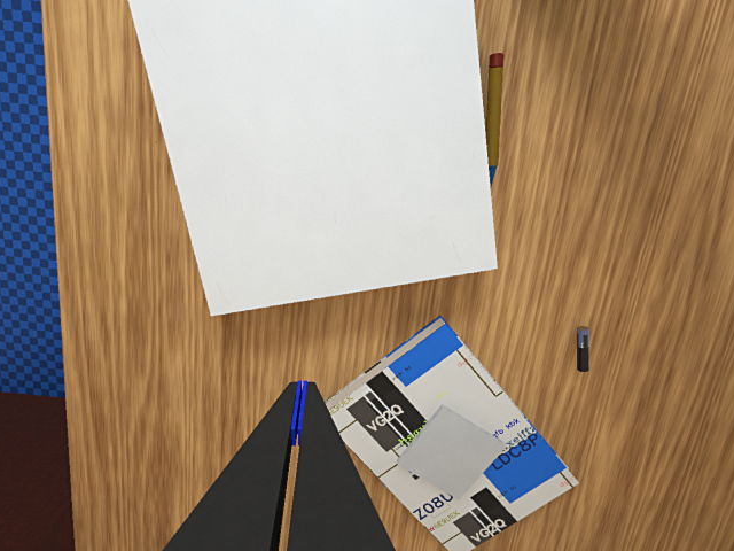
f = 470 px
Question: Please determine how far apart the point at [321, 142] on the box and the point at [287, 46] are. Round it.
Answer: 7 centimetres

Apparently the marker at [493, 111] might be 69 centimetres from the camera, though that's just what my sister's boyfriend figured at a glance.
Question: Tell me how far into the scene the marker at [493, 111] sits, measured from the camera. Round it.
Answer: 40 centimetres

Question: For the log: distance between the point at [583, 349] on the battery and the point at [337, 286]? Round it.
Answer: 25 centimetres

